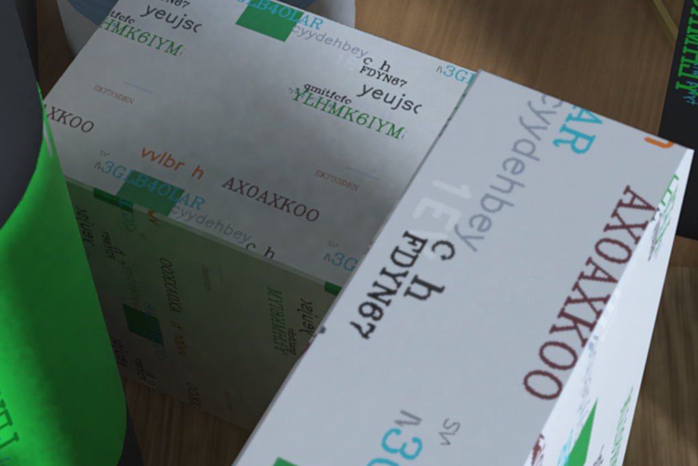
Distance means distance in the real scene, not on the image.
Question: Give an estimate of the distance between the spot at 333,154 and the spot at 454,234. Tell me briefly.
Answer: I'd say 13 centimeters.

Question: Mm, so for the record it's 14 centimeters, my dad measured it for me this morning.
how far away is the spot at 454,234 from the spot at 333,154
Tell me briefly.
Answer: Straight line: 14 centimeters.

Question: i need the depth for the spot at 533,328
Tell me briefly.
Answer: It's 27 centimeters away.

